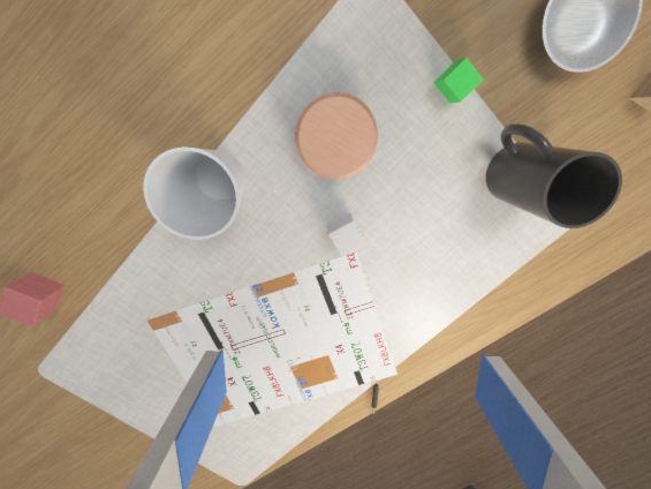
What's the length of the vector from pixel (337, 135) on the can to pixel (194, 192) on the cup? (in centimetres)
16.9 centimetres
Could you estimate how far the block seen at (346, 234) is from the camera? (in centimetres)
37.1 centimetres
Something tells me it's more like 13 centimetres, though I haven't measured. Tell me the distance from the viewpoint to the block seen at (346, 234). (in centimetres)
37.1 centimetres
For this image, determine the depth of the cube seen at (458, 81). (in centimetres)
32.1 centimetres
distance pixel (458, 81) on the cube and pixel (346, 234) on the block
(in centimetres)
19.1 centimetres
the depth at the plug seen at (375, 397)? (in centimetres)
49.6 centimetres
